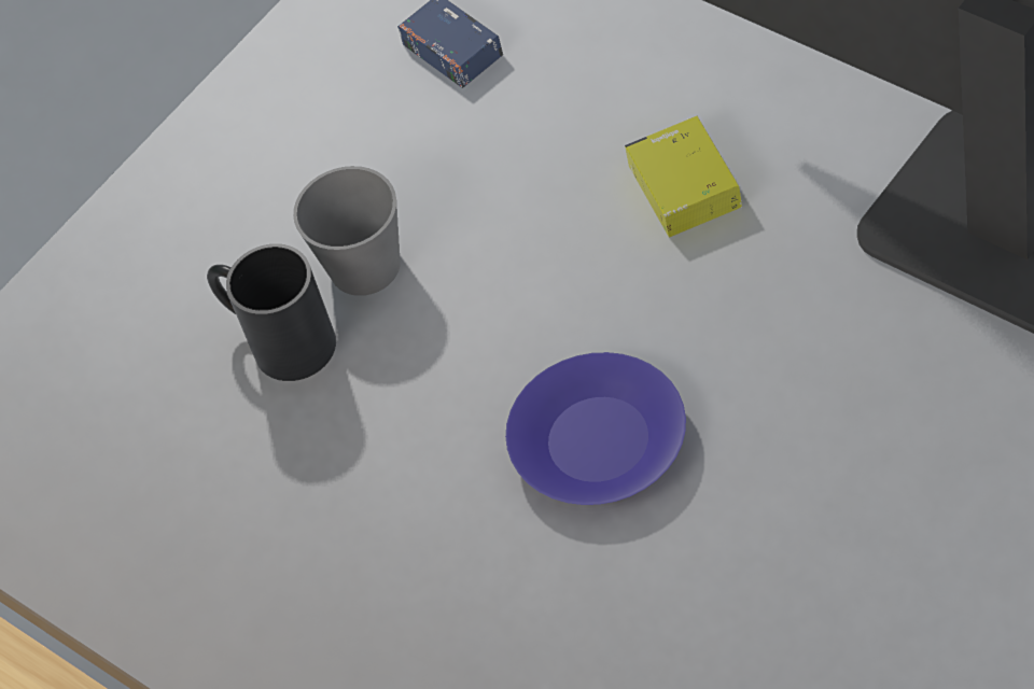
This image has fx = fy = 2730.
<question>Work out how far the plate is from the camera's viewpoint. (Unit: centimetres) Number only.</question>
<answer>215</answer>
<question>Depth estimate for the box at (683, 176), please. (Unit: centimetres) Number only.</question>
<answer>225</answer>
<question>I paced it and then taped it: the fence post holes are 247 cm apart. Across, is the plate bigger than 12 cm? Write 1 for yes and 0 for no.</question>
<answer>1</answer>
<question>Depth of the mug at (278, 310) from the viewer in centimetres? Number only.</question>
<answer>215</answer>
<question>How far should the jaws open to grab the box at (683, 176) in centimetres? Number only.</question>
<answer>7</answer>
